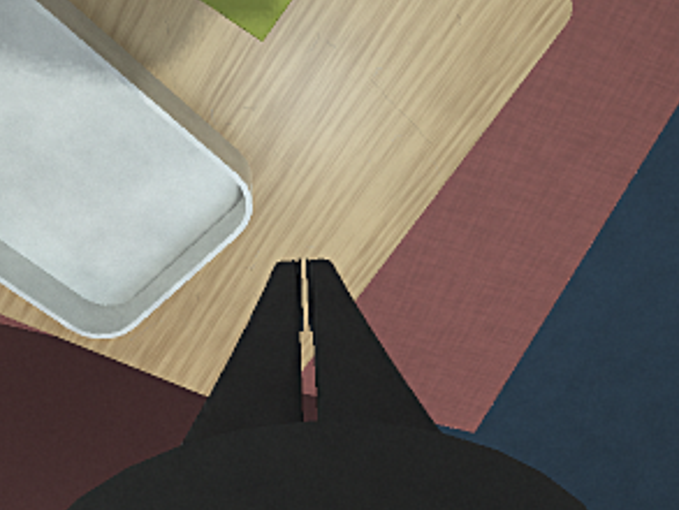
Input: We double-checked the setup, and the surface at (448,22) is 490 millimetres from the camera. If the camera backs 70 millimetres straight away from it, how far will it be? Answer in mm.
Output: It works out to 560 millimetres.
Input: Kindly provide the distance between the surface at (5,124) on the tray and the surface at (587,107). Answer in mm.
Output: The 3D distance between the surface at (5,124) on the tray and the surface at (587,107) comes to 402 millimetres.
